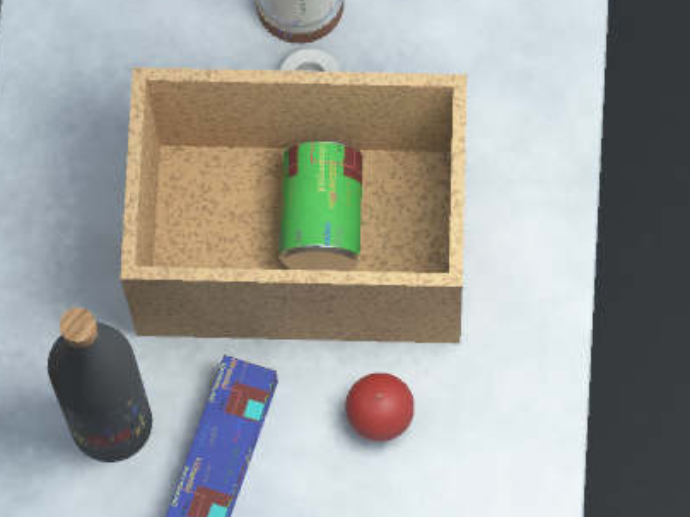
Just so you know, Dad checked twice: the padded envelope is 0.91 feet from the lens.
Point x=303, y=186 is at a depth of 9.5 feet.
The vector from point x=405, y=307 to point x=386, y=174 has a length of 0.6 feet.
